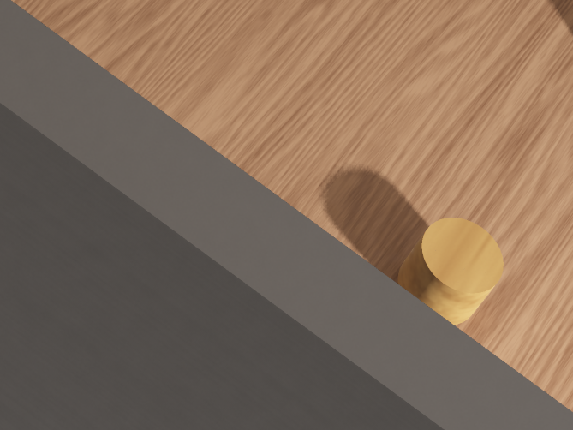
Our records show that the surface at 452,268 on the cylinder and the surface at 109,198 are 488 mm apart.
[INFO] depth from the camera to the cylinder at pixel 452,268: 947 mm
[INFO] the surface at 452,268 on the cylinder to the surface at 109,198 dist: 488 mm
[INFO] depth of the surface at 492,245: 960 mm
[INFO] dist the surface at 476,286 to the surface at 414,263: 27 mm
